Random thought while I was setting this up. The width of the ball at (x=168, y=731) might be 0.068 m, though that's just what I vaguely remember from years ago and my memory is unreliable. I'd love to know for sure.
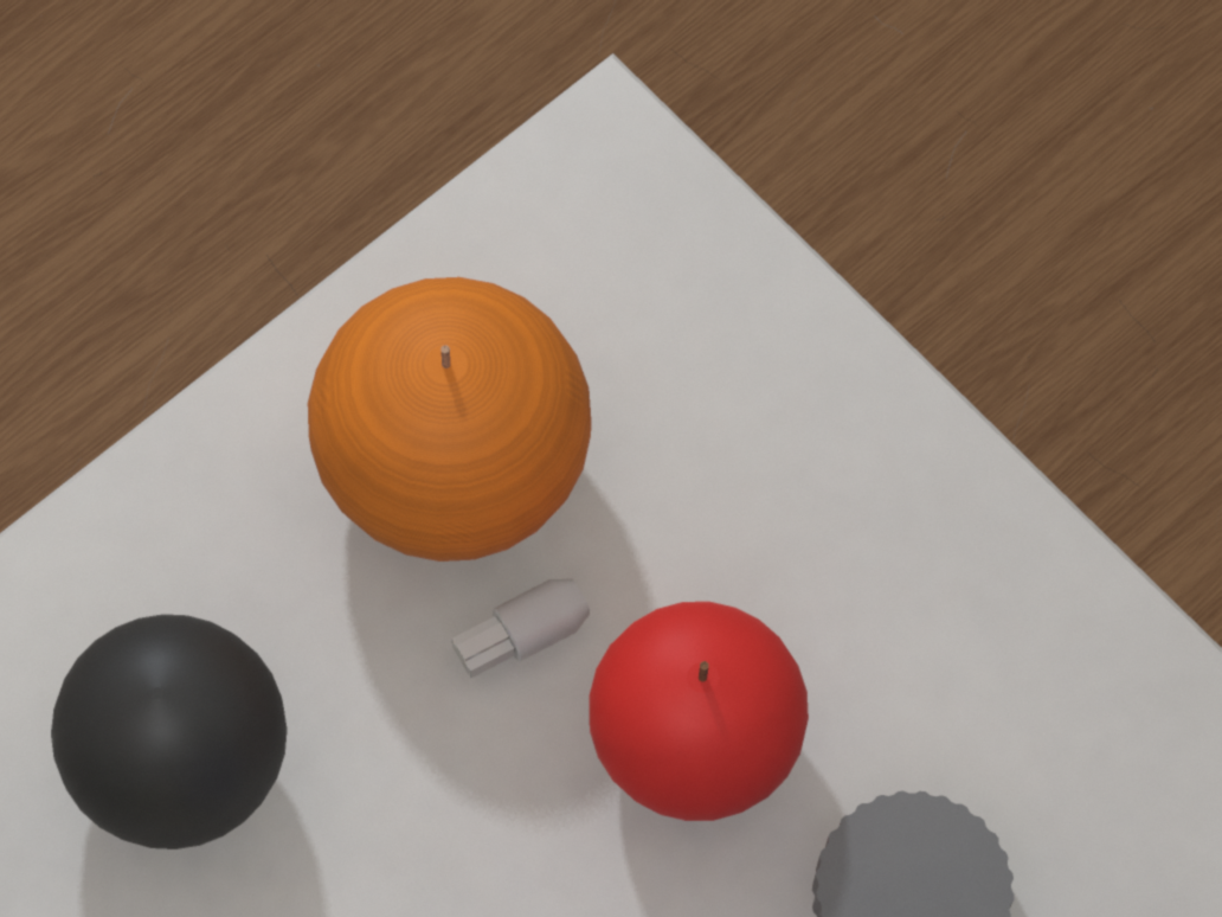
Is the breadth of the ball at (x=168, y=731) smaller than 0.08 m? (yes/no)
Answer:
Yes
